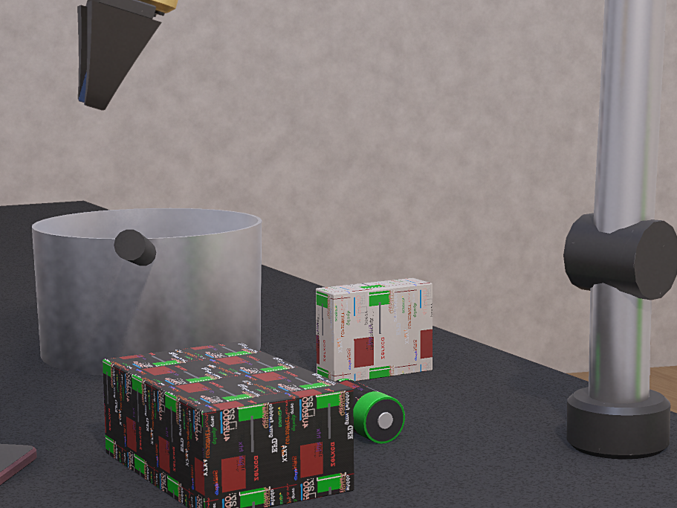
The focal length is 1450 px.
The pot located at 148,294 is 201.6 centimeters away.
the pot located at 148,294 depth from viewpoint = 201.6 centimeters
